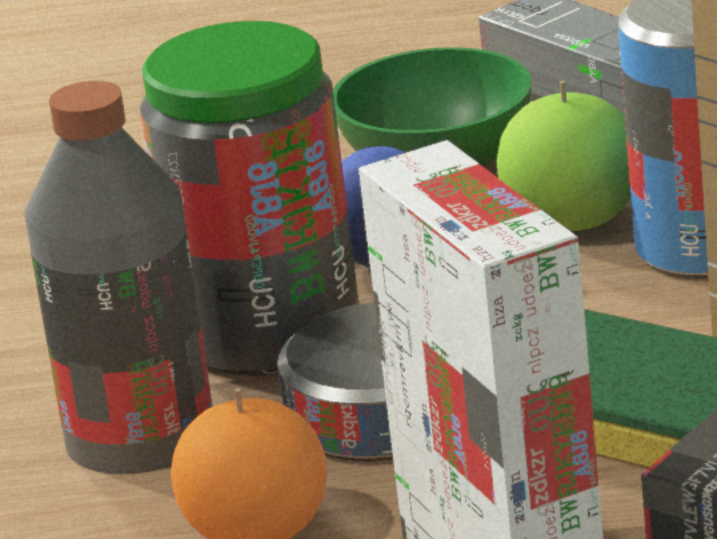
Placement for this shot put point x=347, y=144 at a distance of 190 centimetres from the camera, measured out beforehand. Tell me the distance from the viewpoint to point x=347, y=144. 190 centimetres
